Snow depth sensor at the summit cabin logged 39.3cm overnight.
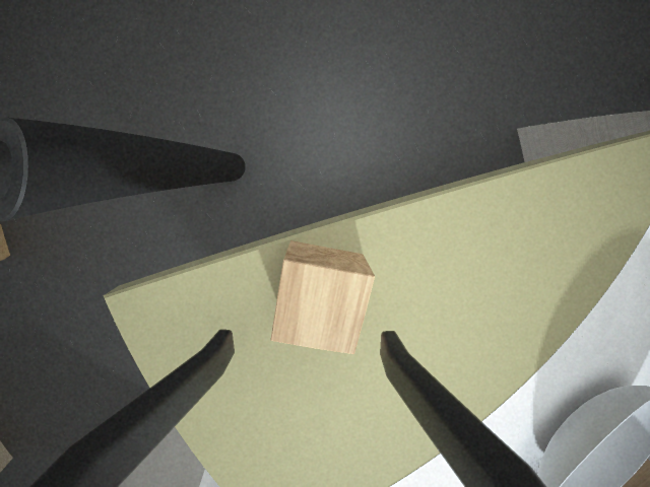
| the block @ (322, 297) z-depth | 17.2cm |
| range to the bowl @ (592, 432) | 19.2cm |
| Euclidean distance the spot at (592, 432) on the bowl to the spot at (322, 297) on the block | 28.2cm |
